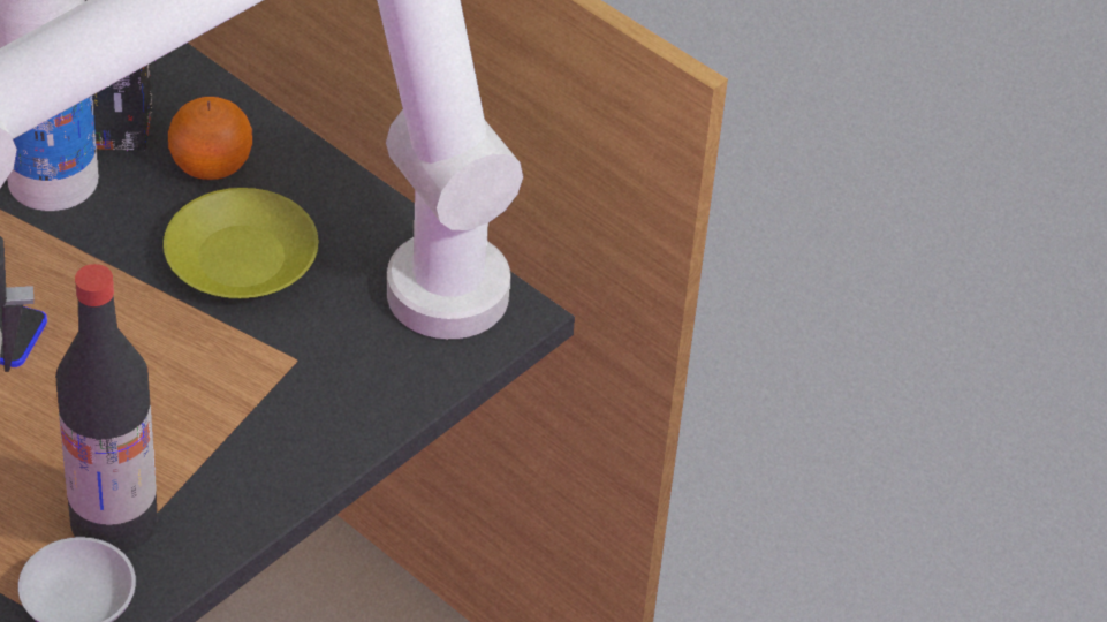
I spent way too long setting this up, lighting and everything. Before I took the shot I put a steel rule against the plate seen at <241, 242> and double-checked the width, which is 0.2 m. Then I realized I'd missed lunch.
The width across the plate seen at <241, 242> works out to 0.2 m.
